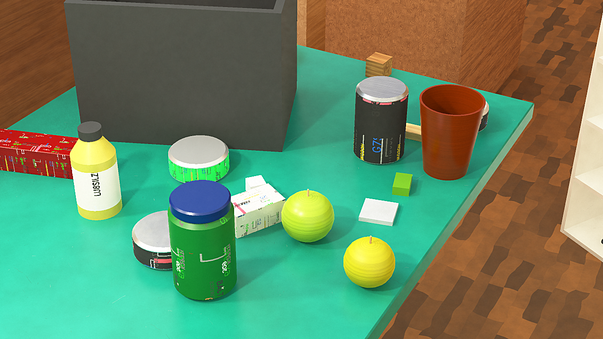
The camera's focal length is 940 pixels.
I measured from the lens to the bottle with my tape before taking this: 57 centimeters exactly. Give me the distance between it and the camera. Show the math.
Distance from the camera ≈ 57.0 cm (from the question)
There's nothing to calculate: the depth is 57.0 cm.
